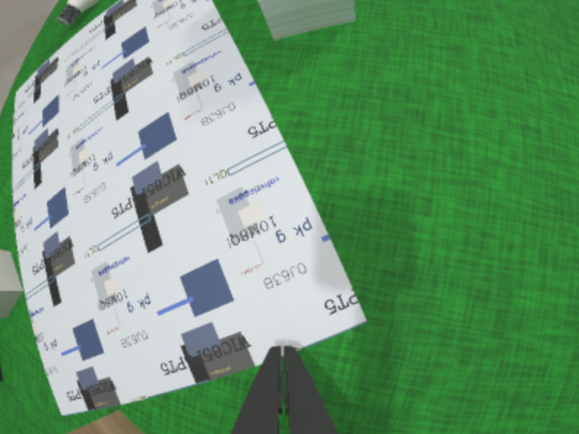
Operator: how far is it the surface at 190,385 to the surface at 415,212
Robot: Around 13.3 cm, point to point.
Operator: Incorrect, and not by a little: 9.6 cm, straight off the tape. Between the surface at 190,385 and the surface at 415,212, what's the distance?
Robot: 9.6 cm
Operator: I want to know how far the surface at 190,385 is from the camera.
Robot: It's 9.9 cm away.
